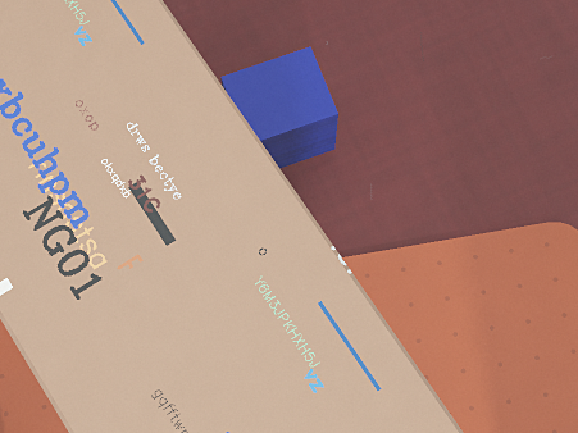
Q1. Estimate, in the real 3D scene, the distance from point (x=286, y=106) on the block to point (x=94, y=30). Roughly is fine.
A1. 10 in

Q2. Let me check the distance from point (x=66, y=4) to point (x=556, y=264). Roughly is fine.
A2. 12 in

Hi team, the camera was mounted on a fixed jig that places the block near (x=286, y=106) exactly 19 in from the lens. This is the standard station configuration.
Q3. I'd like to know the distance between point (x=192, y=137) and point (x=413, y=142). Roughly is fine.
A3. 12 in

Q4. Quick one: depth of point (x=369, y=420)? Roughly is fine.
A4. 8 in

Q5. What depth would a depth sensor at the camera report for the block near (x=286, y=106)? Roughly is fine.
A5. 19 in

